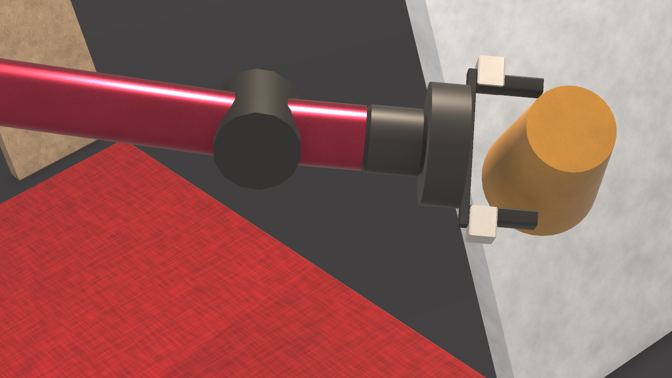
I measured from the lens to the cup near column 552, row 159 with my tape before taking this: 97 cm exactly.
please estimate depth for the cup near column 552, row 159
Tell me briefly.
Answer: It's 97 cm.
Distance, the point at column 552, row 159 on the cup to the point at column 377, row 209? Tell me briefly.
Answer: 240.3 cm
